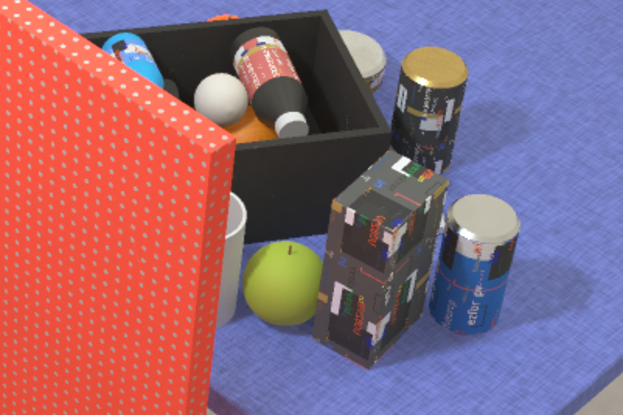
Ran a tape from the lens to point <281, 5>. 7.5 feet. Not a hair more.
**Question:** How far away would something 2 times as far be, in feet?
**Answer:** That would be 15 feet.

